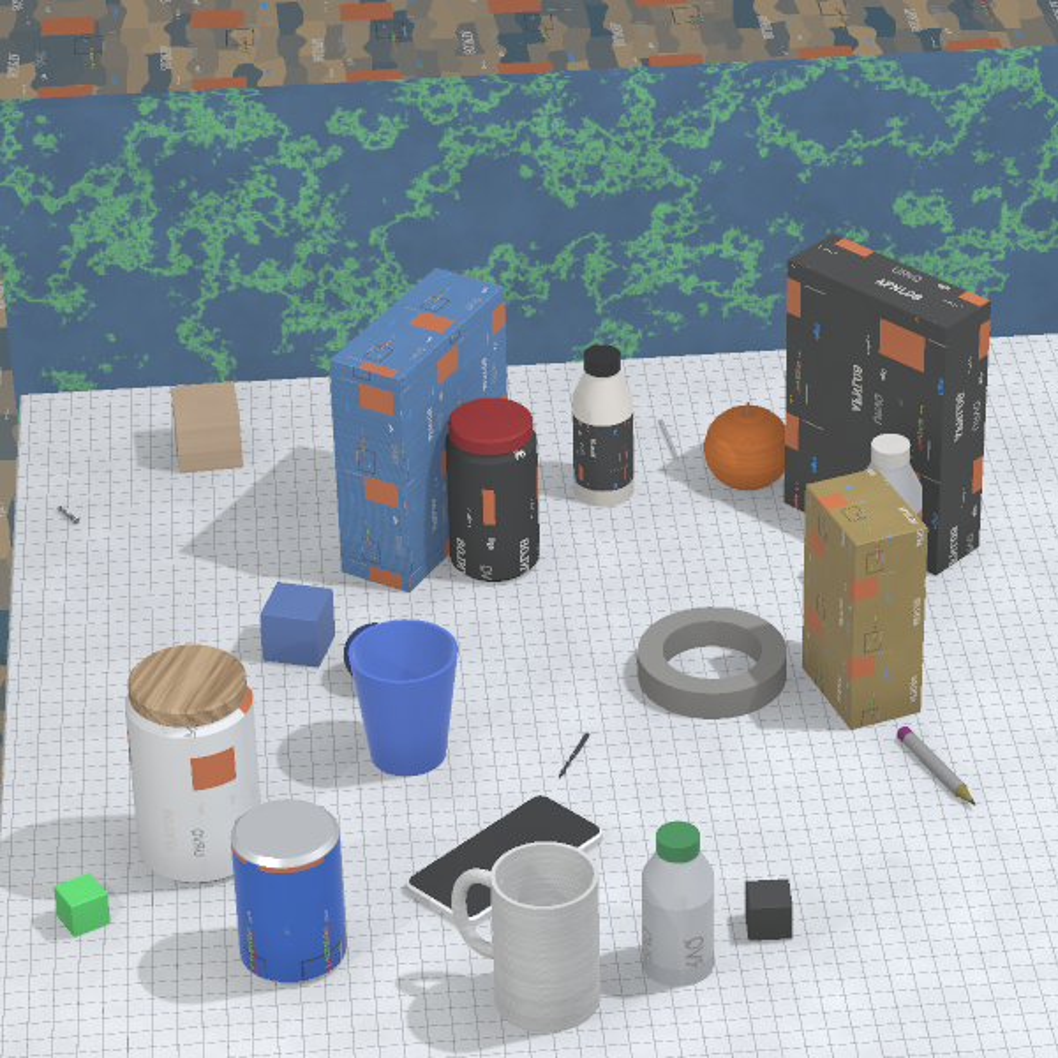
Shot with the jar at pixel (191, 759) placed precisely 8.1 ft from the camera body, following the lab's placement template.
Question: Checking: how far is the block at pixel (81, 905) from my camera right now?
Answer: roughly 8.1 ft

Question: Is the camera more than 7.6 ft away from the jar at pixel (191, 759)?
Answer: yes

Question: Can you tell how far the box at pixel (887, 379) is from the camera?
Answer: roughly 9.1 ft

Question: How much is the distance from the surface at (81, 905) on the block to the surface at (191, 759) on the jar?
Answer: roughly 0.4 ft

